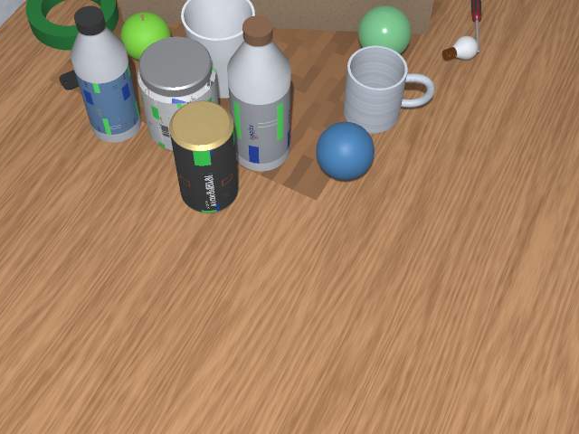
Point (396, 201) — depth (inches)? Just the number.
37.7
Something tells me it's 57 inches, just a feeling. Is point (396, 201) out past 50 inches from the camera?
No
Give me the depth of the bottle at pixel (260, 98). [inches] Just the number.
34.3
